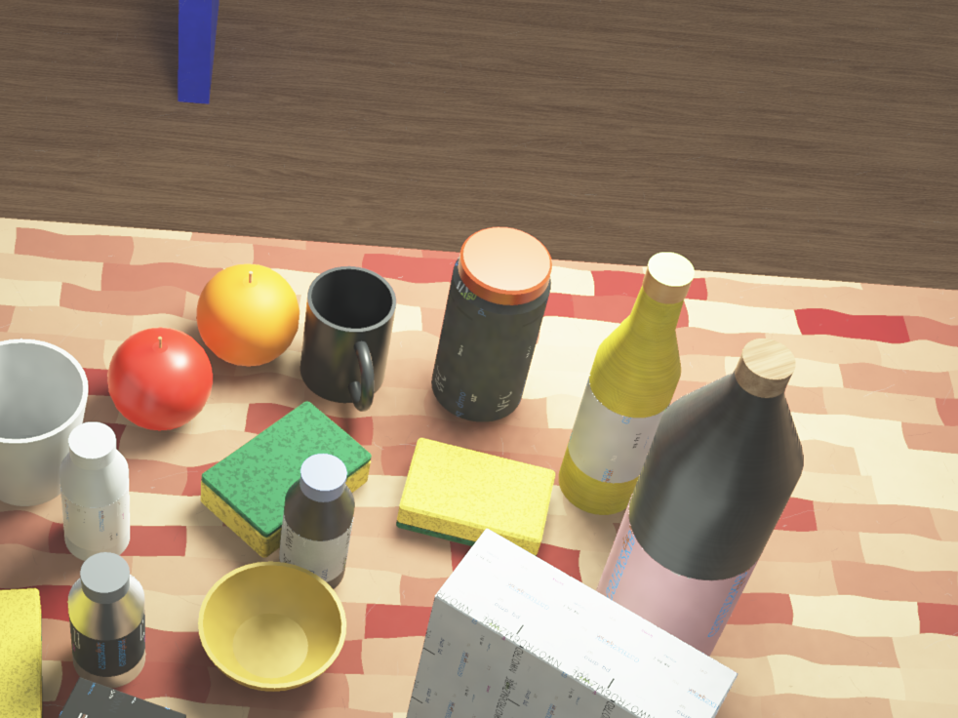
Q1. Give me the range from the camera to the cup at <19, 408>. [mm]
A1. About 1176 mm.

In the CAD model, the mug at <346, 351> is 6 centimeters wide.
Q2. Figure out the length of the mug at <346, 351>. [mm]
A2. It's 96 mm long.

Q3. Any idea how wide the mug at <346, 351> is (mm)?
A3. 60 mm wide.

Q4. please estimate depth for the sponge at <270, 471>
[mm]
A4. 1083 mm from the camera.

